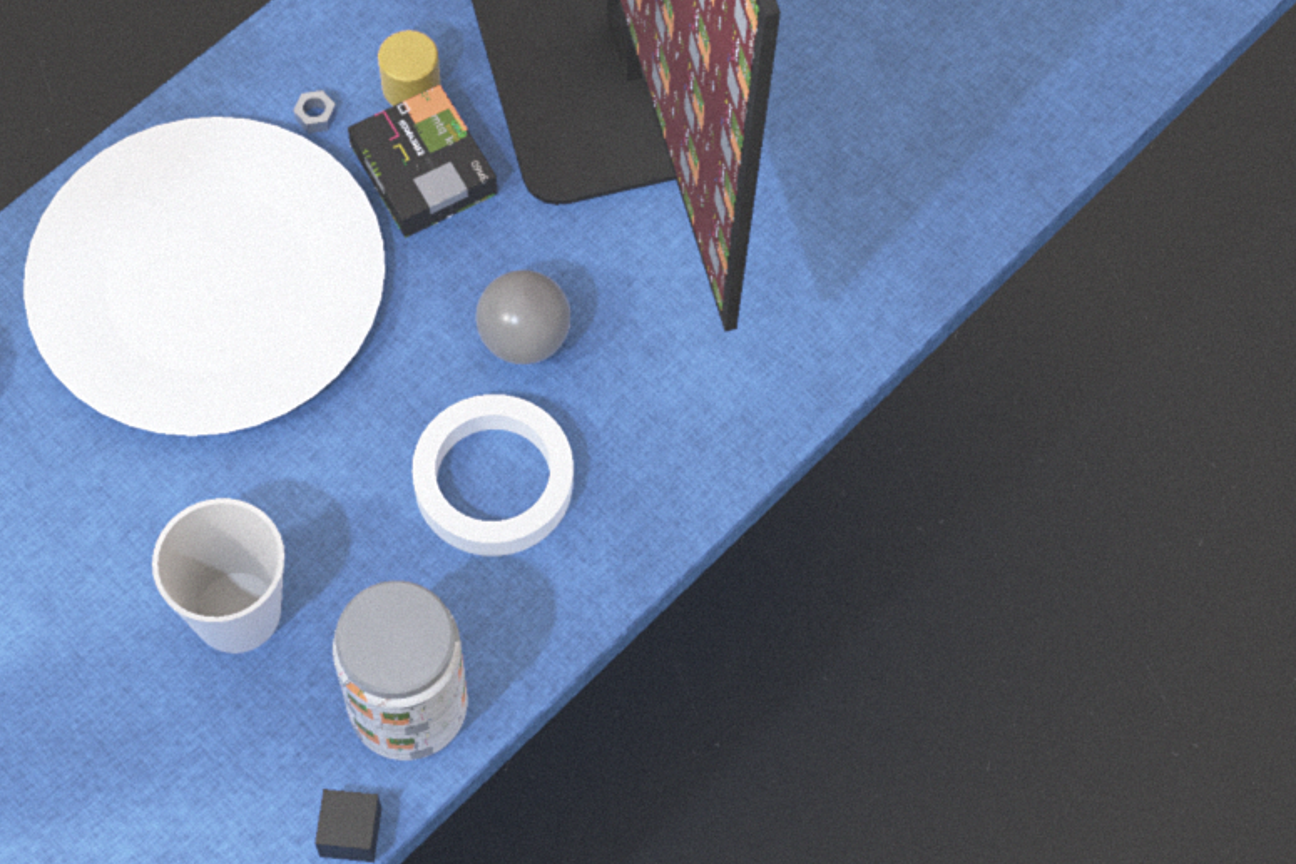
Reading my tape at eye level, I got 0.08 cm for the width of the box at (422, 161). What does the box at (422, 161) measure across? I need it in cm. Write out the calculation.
0.08 cm can't be right, so I'll go by the picture.
Depth: about 168.3 cm
Edge pixels: (374, 184), (471, 136)
Size in the image = sqrt((471 - 374)^2 + (184 - 136)^2) = 108 px
Focal length: about 2420 px
Actual size = depth * size in the image / focal length = 168.3 * 108 / 2420 = 7.5 cm
